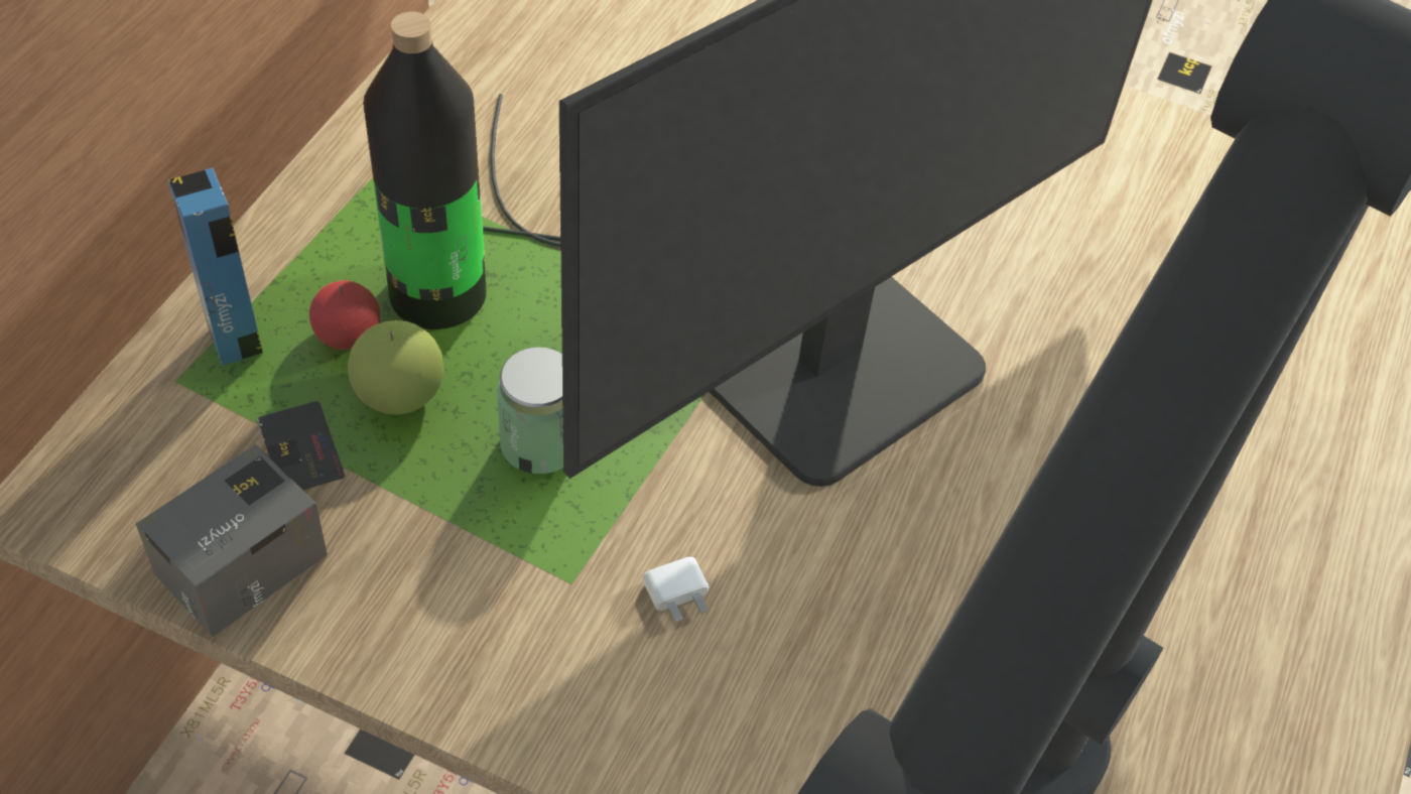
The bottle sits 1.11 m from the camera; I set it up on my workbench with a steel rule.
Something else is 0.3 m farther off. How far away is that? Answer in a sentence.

That would be 1.41 m.

